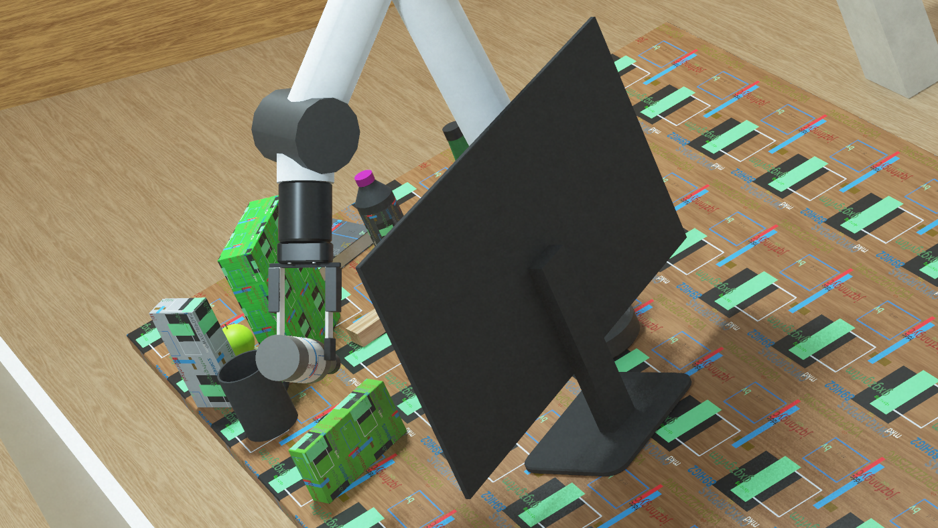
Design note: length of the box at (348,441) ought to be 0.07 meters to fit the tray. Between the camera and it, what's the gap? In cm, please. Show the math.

Real size ≈ 17.7 cm
Opposite edges: (304, 481), (392, 400)
Size in the image = √((392 − 304)² + (481 − 400)²) = 120 px
Focal length ≈ 3010 px
Distance from the camera = focal length × real size ÷ size in the image = 3010 × 17.7 ÷ 120 = 444.0 cm
